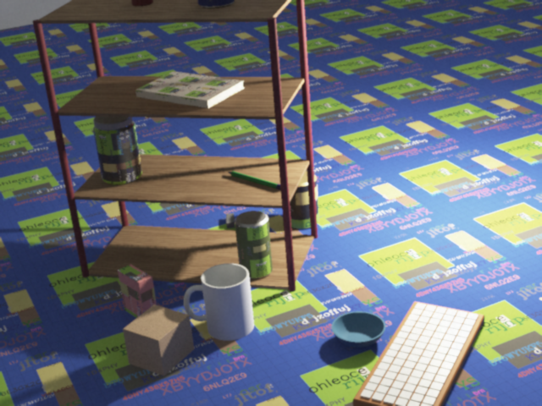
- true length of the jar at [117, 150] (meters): 0.14
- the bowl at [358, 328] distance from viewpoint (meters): 1.6
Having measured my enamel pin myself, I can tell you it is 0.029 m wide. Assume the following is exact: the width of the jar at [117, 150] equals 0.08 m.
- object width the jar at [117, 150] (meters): 0.08
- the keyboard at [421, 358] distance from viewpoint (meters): 1.5
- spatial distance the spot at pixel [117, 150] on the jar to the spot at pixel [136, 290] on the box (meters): 0.29
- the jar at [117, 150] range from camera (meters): 1.78
